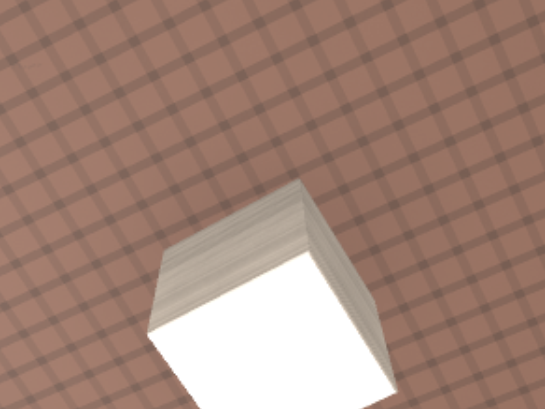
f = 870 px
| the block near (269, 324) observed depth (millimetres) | 205 |
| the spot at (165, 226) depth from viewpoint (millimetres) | 243 |
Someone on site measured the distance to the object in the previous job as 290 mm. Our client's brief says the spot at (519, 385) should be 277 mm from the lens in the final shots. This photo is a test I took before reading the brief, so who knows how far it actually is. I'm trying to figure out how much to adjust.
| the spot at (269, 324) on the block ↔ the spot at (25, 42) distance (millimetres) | 95 |
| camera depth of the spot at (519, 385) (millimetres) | 266 |
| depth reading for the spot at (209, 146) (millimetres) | 233 |
